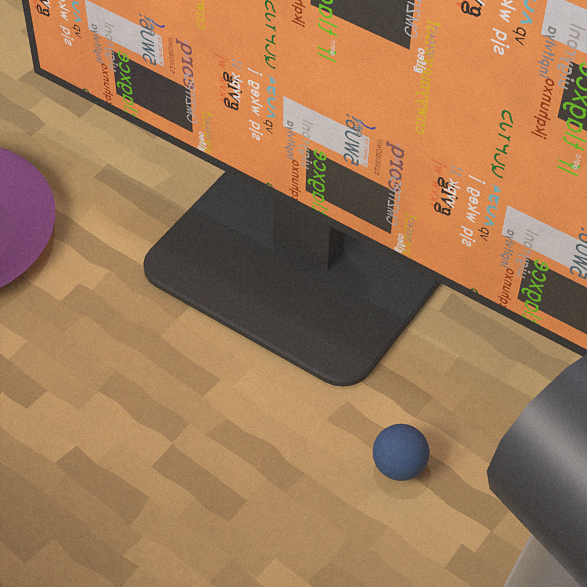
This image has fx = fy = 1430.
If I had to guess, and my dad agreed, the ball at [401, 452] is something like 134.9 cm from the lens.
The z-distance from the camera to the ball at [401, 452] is 105.1 cm.
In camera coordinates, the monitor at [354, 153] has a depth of 104.9 cm.
